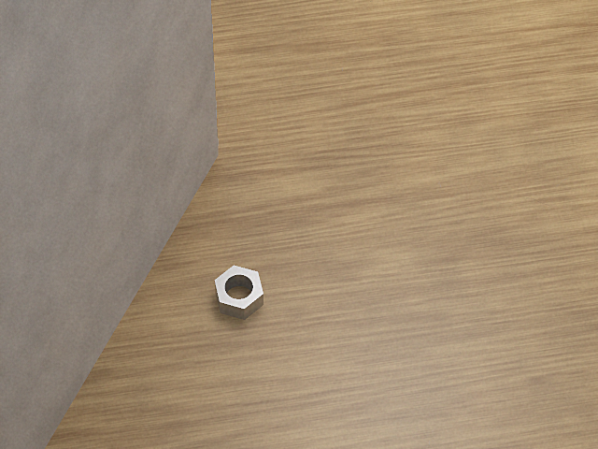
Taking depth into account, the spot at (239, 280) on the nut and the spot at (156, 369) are 9 cm apart.
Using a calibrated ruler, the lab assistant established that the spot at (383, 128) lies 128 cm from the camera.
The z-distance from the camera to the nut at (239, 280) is 120 cm.
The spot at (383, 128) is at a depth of 128 cm.
